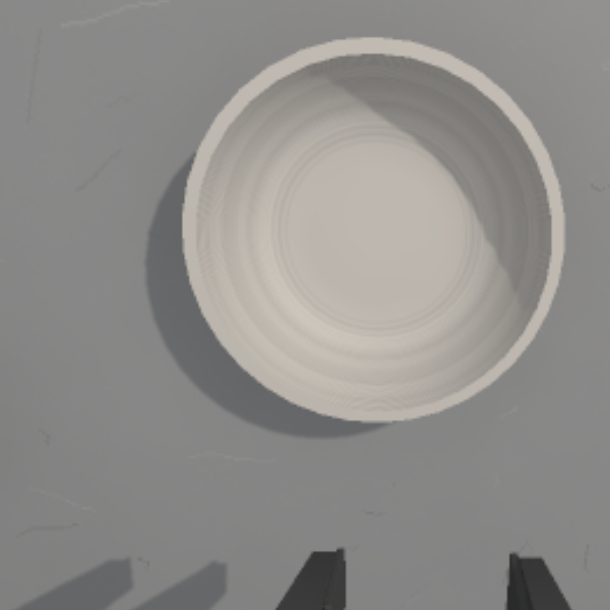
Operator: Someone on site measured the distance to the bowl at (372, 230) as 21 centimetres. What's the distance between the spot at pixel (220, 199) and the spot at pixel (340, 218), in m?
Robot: 0.035
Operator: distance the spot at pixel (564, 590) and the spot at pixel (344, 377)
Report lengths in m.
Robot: 0.128
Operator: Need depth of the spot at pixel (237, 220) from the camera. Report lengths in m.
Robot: 0.206
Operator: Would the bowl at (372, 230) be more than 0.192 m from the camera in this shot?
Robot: Yes
